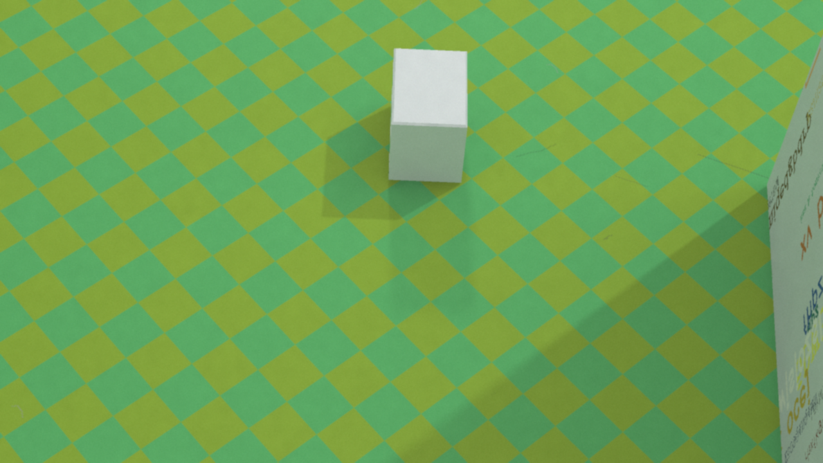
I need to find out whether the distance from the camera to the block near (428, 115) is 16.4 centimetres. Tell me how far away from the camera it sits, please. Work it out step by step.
Real size ≈ 5.9 cm
Endpoints: (426, 181), (432, 50)
Size in the image = √((432 − 426)² + (181 − 50)²) = 131 px
Focal length ≈ 1550 px
Distance from the camera = focal length × real size / size in the image = 1550 × 5.9 / 131 = 69.8 cm
